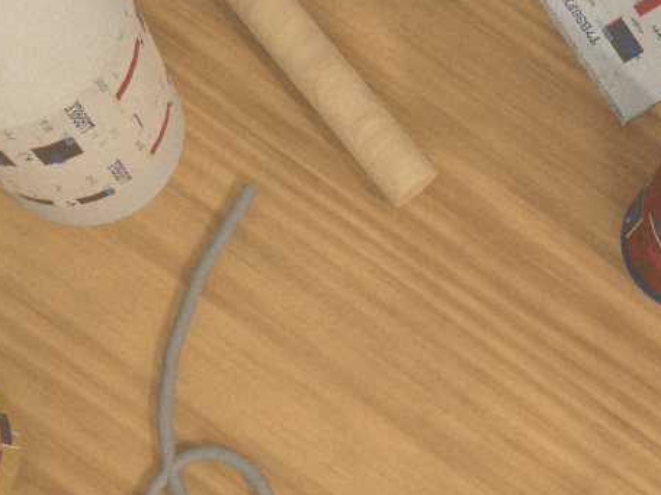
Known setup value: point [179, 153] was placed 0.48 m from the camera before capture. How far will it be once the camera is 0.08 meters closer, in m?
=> 0.4
